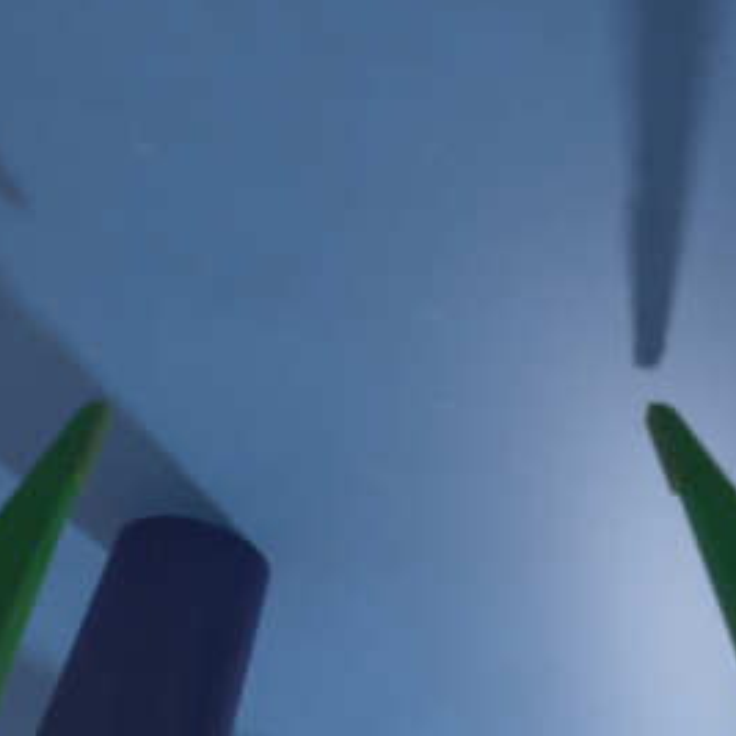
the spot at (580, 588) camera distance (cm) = 19
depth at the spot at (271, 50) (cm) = 10
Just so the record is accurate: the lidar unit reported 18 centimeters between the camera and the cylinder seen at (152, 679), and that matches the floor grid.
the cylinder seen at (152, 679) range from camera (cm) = 18
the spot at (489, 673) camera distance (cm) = 24
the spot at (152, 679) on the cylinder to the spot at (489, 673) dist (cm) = 10
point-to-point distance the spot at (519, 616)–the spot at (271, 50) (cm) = 15
